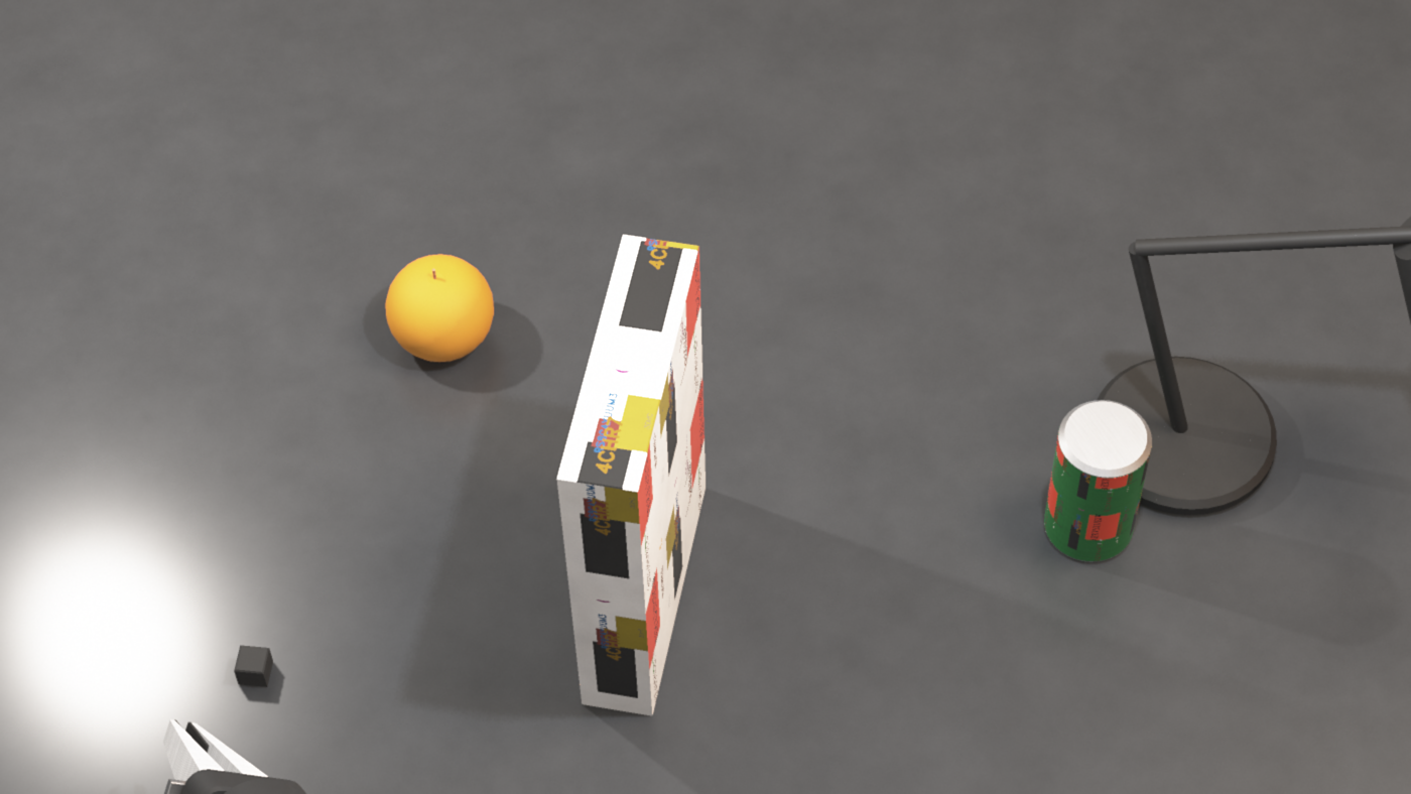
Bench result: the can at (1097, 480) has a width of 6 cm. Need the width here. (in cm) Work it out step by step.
Actual span = 6.0 cm, as given
So the width is 6.0 cm.
